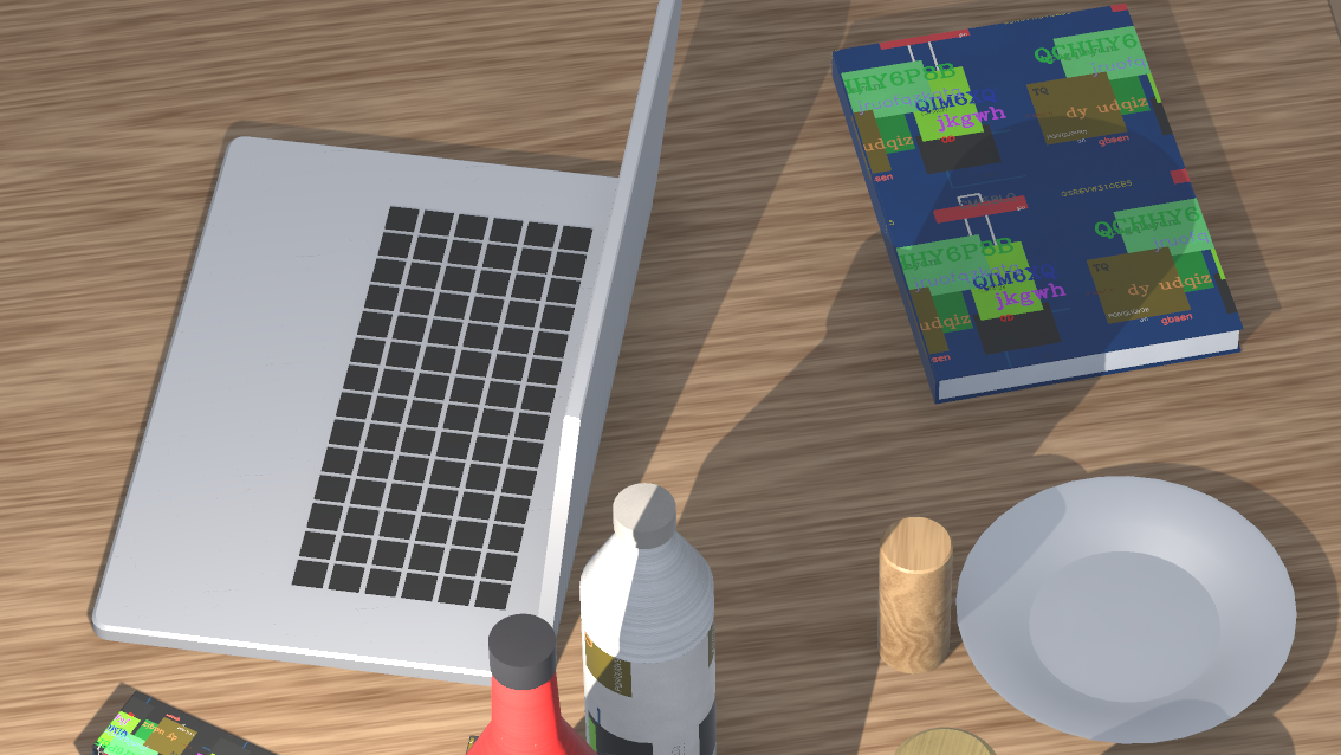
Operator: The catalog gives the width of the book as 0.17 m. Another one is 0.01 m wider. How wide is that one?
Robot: 0.18 m
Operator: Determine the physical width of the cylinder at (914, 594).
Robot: 0.04 m
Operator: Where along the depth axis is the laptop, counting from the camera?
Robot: 2.92 m
